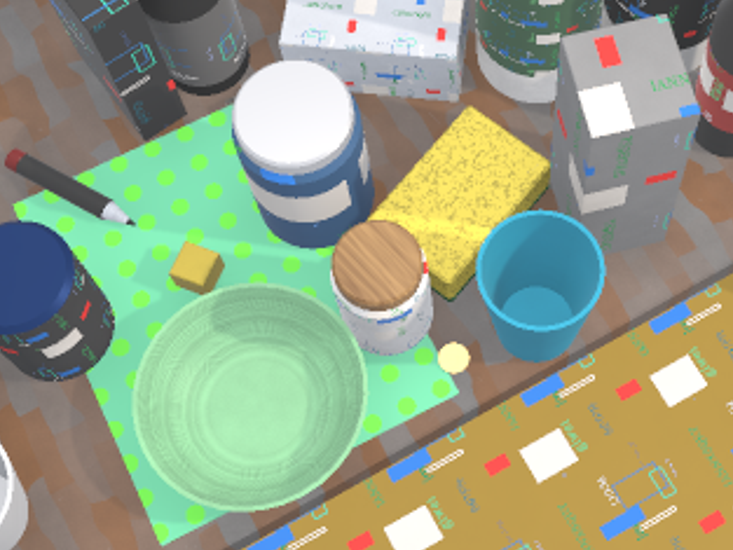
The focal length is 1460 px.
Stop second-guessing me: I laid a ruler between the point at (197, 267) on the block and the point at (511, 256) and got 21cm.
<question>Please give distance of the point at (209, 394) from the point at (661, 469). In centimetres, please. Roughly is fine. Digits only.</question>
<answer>74</answer>
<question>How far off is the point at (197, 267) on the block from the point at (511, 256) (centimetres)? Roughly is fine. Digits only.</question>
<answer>21</answer>
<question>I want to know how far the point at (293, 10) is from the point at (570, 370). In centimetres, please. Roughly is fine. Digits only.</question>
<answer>73</answer>
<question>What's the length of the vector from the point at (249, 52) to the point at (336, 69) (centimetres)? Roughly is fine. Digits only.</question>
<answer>8</answer>
